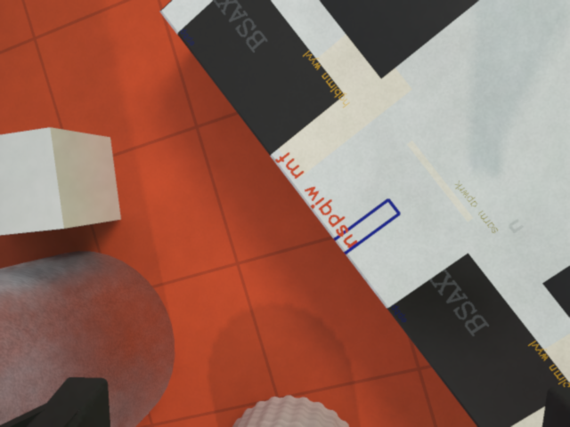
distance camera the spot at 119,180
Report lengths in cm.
19.8 cm.
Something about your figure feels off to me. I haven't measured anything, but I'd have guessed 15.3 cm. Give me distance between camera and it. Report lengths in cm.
19.8 cm.
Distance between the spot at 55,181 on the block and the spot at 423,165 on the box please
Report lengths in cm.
12.4 cm.
